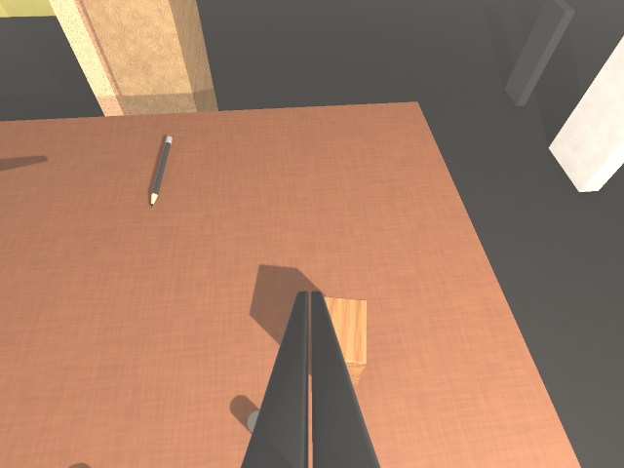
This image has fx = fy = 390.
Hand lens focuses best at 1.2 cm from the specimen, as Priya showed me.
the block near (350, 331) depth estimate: 31 cm
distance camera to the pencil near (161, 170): 48.3 cm
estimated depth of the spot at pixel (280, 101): 206.8 cm
